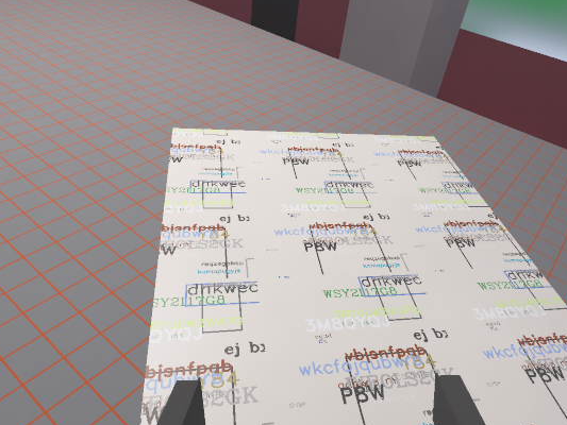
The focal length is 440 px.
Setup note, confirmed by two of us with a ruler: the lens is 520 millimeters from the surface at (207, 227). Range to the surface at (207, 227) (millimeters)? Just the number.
520
